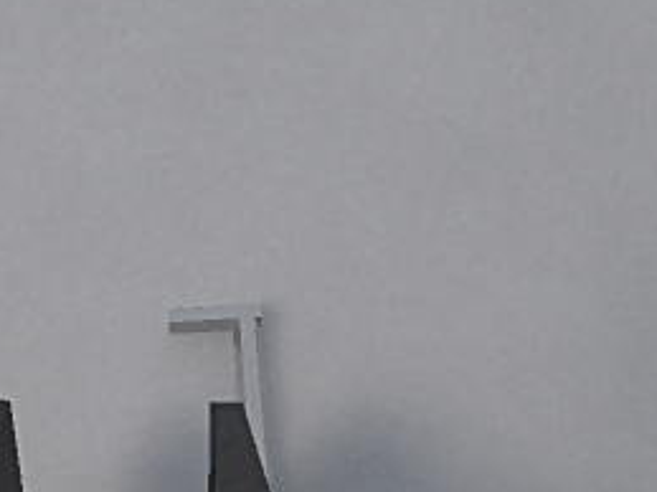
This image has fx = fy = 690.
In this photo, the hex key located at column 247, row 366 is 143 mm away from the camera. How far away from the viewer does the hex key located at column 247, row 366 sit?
143 mm.
